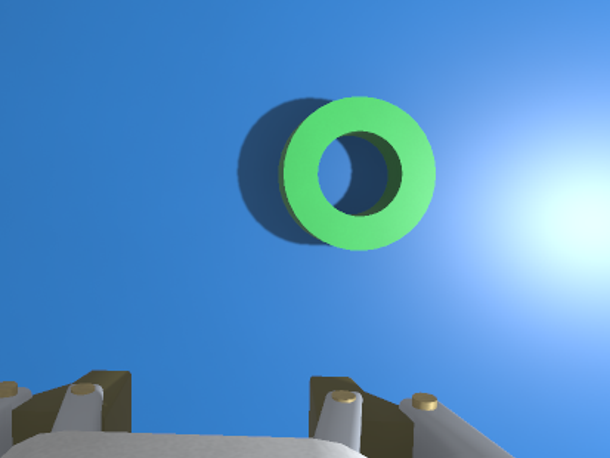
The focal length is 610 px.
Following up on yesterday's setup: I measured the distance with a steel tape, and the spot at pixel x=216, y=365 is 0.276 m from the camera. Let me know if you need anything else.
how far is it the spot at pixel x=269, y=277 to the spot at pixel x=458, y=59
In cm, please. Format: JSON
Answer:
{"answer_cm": 13.2}
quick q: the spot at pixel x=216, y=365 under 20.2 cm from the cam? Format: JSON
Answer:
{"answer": false}
